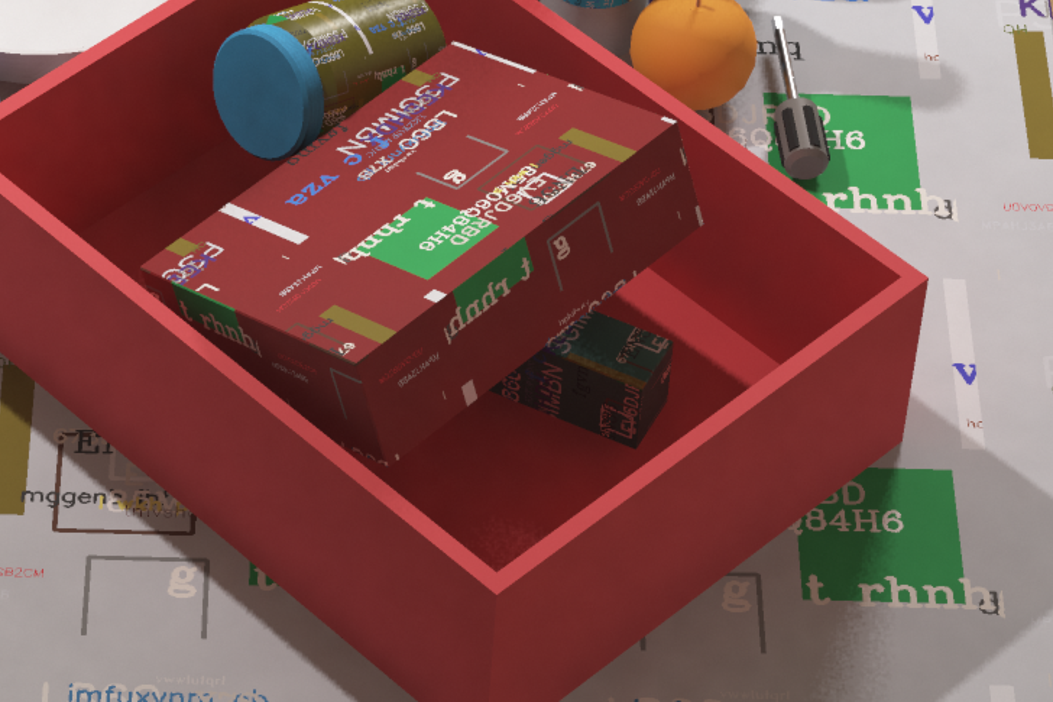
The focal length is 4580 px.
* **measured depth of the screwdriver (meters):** 2.47
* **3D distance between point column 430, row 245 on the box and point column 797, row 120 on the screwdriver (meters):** 0.33
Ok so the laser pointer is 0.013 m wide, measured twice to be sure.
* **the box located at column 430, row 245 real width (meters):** 0.23
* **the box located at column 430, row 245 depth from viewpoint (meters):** 2.21
